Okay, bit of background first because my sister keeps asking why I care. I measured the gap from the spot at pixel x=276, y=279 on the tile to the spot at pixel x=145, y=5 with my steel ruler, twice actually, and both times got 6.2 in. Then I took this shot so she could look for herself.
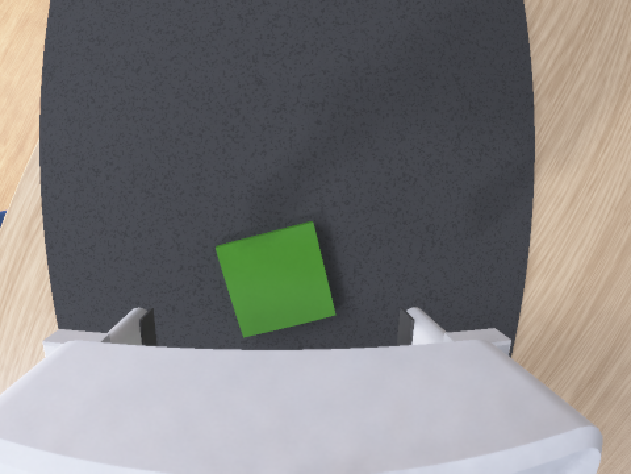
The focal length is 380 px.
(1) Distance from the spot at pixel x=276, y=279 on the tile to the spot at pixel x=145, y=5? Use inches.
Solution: I get 6.2 in.
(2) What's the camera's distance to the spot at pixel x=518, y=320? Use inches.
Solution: The depth is 8.1 in.
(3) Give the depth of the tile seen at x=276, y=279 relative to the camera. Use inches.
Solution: 7.1 in from the camera.
